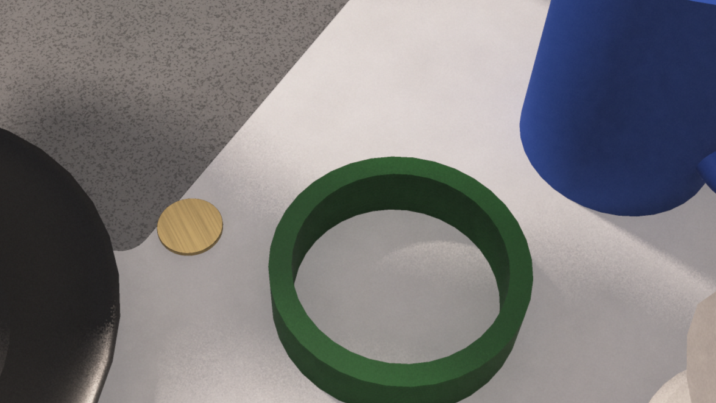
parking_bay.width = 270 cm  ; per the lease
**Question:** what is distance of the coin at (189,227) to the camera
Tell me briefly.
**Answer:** The camera sees the coin at (189,227) at a depth of 37.3 cm.

